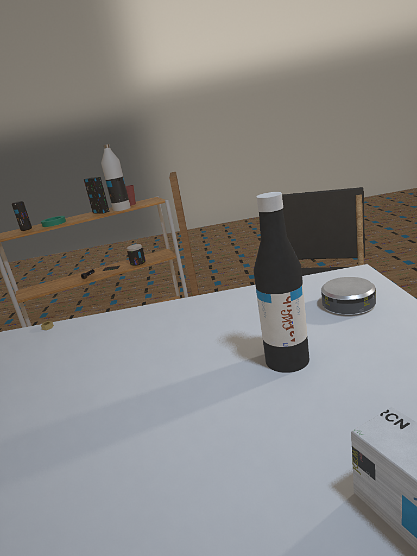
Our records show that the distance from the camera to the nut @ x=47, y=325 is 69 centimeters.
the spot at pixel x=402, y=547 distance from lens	27 centimeters.
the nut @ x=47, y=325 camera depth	69 centimeters.
